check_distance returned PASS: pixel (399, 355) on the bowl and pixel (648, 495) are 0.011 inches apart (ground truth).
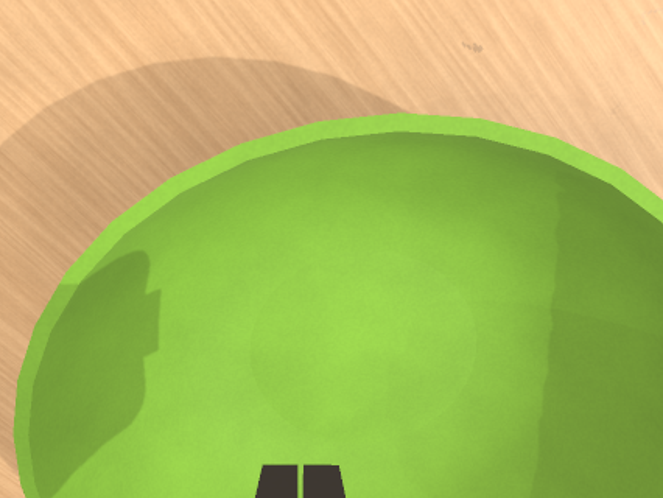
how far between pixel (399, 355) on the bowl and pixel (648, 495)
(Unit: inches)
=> 0.011 inches can't be right. It looks like about 2.7 inches.
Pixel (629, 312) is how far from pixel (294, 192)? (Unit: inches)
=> 3.2 inches
